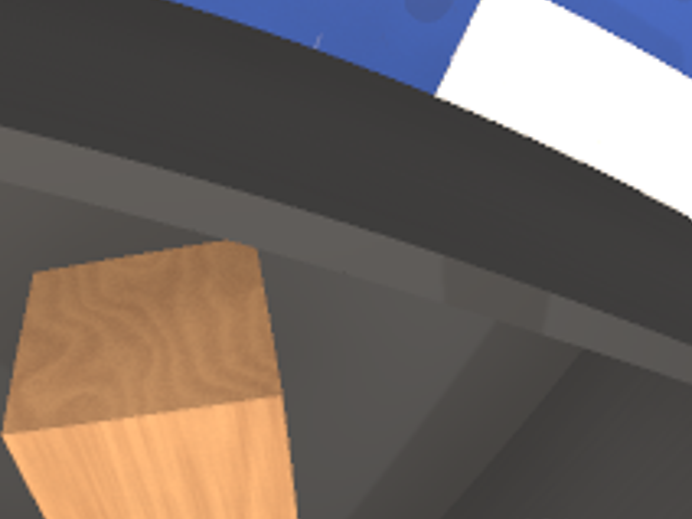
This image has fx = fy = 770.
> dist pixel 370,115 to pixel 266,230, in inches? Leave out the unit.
1.8
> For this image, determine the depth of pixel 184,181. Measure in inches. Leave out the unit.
3.1
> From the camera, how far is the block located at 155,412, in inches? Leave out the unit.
4.7
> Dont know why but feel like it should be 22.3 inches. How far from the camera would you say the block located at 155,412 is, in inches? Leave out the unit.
4.7
